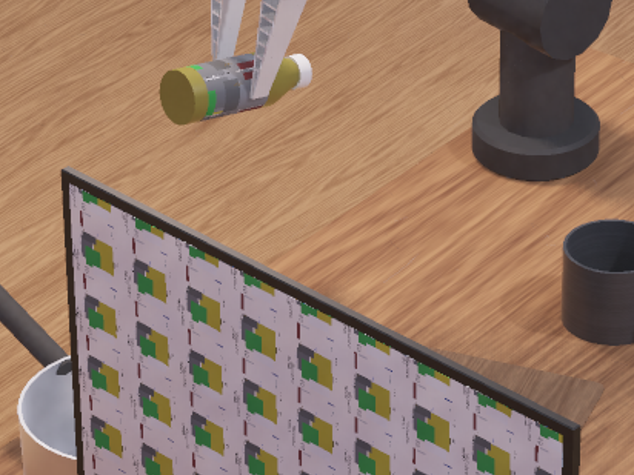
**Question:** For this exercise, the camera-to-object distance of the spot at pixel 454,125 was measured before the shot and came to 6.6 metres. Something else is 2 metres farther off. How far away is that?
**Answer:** 8.6 metres

